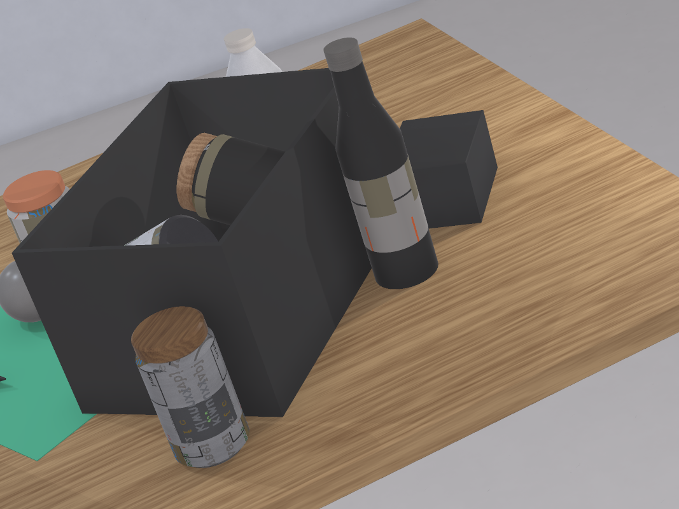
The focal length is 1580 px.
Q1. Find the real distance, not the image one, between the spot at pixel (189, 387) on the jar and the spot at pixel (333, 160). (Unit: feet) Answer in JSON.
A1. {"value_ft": 0.9}

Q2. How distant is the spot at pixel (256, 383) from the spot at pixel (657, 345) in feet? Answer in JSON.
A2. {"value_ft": 4.9}

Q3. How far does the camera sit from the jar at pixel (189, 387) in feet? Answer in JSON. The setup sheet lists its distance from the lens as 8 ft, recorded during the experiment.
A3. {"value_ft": 8}

